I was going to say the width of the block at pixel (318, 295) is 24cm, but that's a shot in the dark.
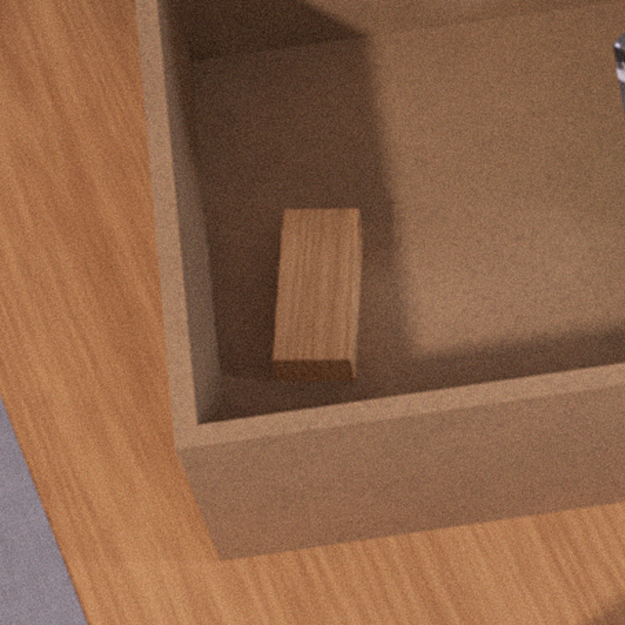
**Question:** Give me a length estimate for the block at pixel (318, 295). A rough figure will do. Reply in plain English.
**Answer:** I make the block at pixel (318, 295) about 9cm.

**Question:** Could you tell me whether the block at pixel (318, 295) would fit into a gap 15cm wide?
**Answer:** Yes

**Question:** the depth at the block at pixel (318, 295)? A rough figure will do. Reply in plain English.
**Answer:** About 107cm from the camera.

